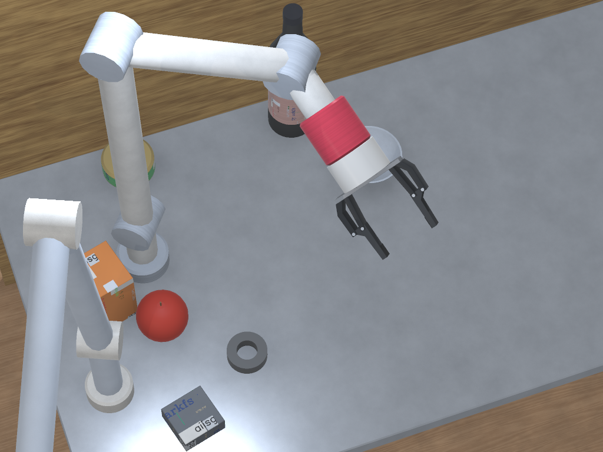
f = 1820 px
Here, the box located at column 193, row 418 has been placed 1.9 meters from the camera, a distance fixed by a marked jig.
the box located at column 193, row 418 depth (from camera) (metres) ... 1.9
